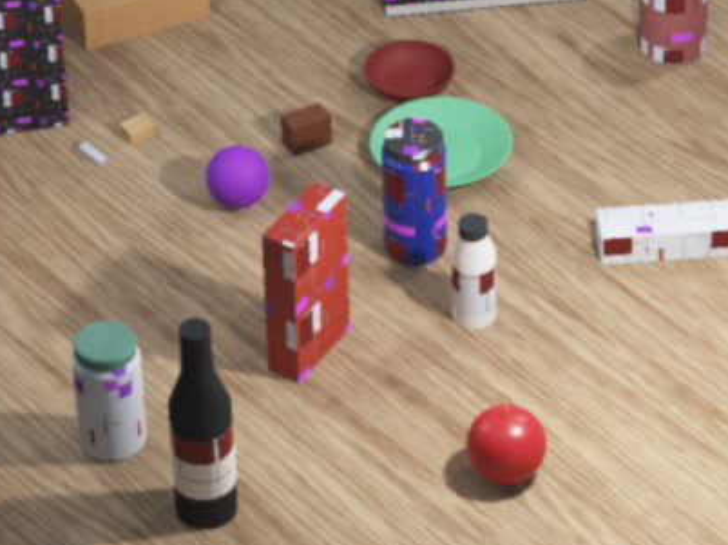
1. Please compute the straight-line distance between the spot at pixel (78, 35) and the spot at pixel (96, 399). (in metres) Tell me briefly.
Just about 0.68 metres.
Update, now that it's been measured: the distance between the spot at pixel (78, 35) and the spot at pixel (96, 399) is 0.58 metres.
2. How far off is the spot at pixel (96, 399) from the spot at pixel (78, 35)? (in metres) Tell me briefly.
0.58 metres, as you mentioned.
